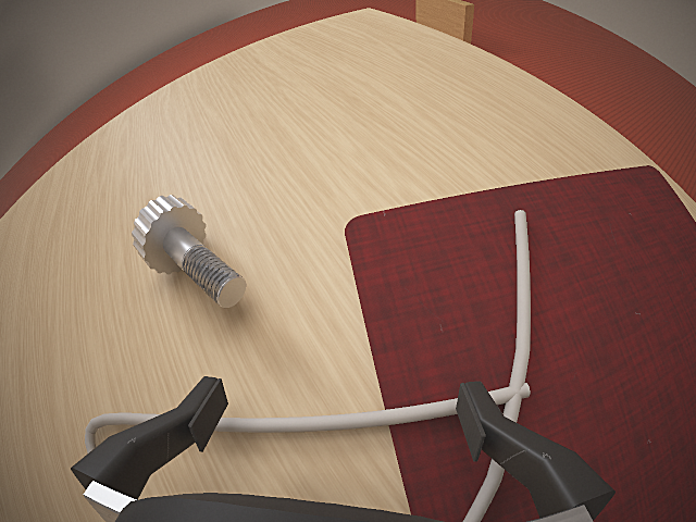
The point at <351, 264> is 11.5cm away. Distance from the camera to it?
11.5cm
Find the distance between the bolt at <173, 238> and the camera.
roughly 10.8cm
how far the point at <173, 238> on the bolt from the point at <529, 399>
roughly 13.4cm
